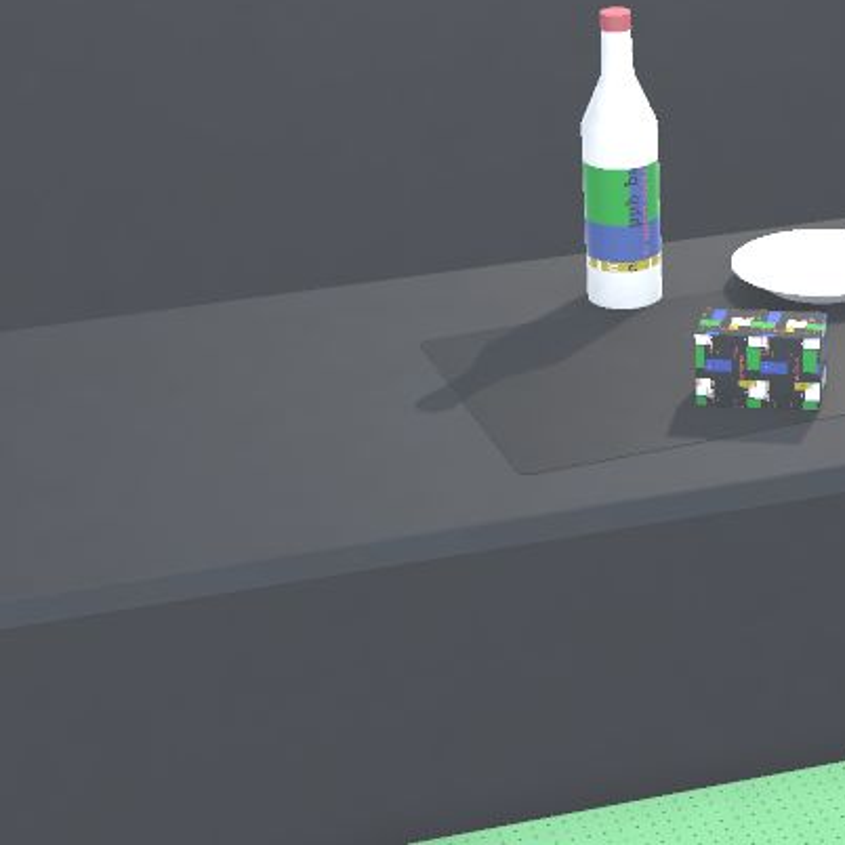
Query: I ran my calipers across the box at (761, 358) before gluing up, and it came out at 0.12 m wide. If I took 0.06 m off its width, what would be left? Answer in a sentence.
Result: It works out to 0.06 m.
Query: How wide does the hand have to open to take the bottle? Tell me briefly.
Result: 0.07 m
